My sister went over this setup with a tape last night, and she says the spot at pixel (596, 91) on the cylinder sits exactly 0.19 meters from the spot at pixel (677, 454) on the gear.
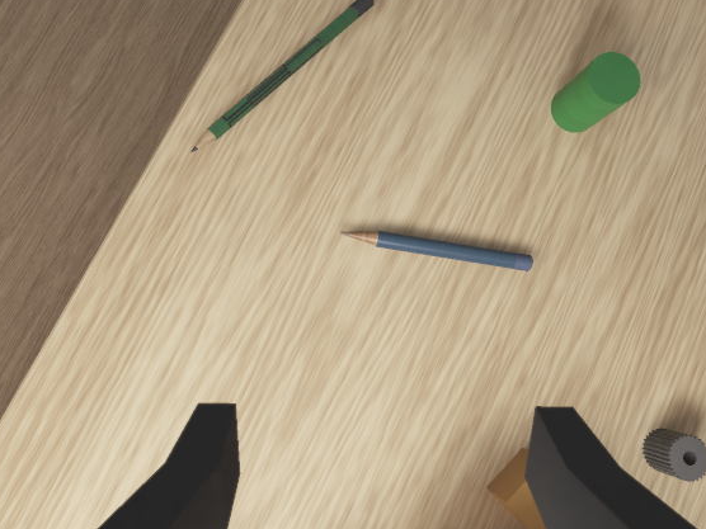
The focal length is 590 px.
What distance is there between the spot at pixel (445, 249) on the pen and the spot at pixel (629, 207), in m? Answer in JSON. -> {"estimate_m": 0.115}
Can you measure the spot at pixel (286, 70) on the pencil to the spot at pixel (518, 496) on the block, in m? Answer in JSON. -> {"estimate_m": 0.251}
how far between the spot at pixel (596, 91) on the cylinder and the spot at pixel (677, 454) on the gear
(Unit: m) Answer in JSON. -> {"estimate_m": 0.19}
